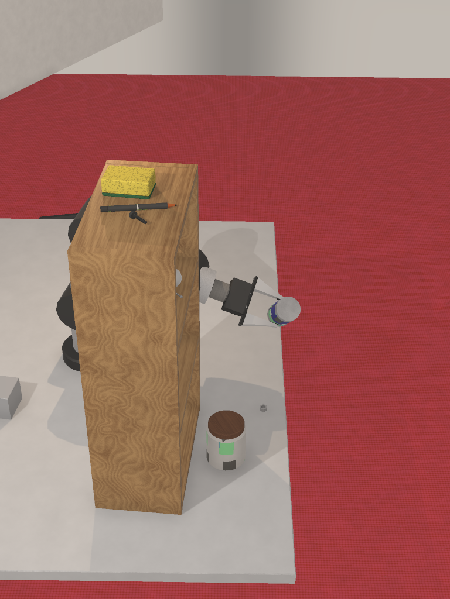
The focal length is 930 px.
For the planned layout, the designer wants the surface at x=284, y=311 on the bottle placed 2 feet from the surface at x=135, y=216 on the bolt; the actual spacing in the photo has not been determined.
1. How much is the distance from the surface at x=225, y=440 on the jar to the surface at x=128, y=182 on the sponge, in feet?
2 feet
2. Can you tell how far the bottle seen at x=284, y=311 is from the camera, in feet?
6.7 feet
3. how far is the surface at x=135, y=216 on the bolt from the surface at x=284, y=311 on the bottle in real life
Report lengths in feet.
1.8 feet
